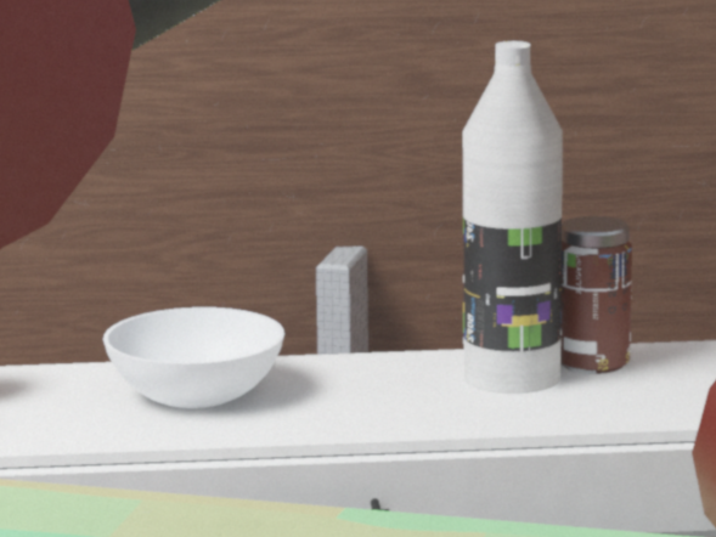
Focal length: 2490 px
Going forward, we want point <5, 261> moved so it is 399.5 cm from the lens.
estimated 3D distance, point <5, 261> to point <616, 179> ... 71.7 cm
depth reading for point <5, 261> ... 287.5 cm
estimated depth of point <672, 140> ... 289.3 cm
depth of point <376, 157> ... 287.2 cm
